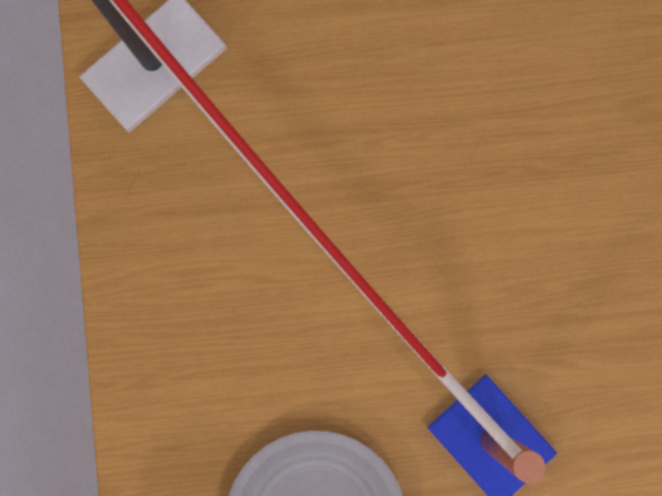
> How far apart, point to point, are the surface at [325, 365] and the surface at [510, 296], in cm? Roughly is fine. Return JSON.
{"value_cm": 18}
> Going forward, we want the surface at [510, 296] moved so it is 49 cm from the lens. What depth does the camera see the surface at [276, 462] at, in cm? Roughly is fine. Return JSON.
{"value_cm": 91}
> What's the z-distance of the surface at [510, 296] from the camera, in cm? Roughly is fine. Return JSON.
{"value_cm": 93}
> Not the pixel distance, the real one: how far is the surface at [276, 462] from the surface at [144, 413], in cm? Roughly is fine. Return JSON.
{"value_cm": 13}
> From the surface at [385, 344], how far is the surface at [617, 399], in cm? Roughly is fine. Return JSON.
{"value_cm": 22}
